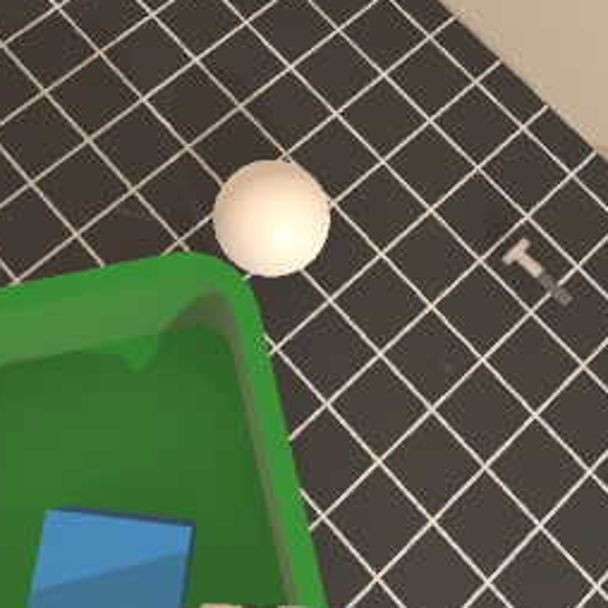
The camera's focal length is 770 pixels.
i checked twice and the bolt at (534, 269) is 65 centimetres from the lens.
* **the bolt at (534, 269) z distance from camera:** 65 centimetres
